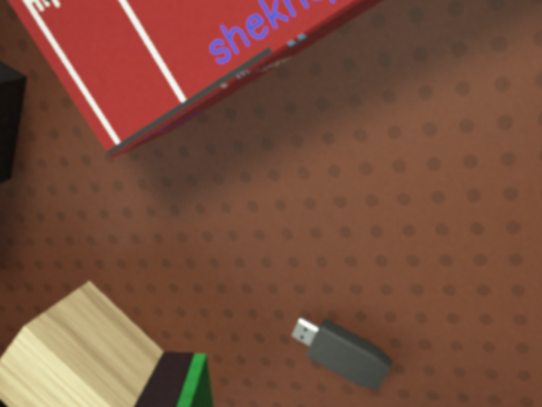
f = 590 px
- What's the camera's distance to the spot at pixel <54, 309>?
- The depth is 21.2 cm.
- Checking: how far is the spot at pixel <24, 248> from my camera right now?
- 23.6 cm, roughly.
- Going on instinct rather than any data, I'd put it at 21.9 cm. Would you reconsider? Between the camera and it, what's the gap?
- That's 23.6 cm.
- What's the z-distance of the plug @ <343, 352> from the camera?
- Its depth is about 18.3 cm.
